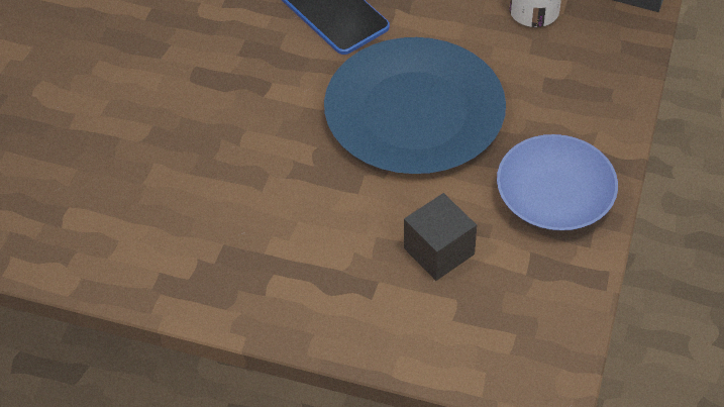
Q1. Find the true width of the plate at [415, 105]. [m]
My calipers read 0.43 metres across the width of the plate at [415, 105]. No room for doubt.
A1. 0.43

